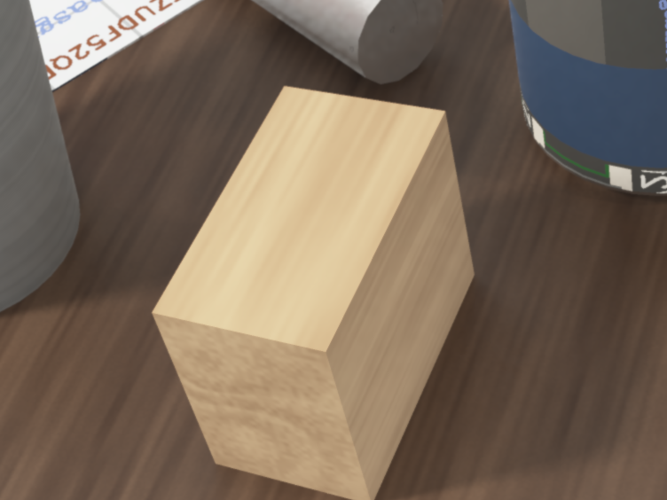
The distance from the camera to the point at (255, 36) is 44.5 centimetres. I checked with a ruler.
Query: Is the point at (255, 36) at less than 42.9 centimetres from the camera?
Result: Nope
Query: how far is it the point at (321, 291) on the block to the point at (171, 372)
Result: About 7.5 centimetres
